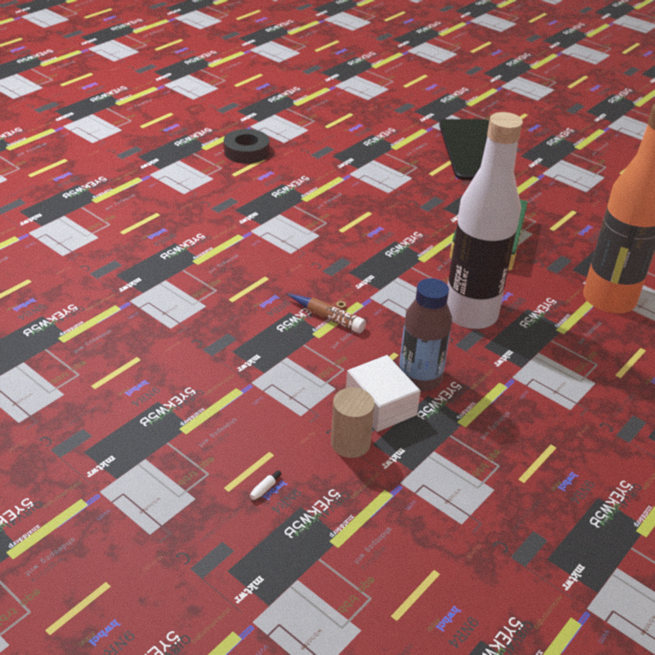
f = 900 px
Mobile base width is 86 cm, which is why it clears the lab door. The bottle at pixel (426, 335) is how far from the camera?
Depth: 83.9 cm.

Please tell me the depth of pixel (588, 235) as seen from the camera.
110.6 cm from the camera.

